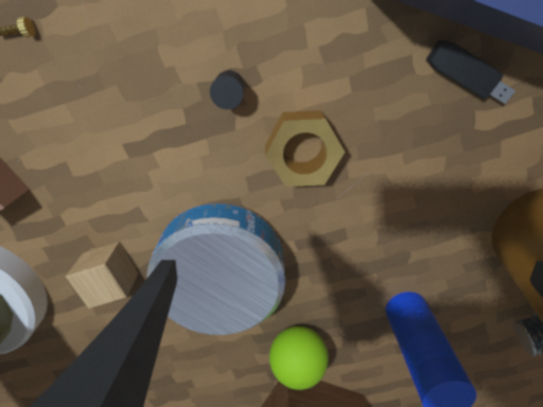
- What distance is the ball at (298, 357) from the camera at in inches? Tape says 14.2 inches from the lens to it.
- 14.2 inches
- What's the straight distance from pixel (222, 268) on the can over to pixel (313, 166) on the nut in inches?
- Roughly 4.4 inches
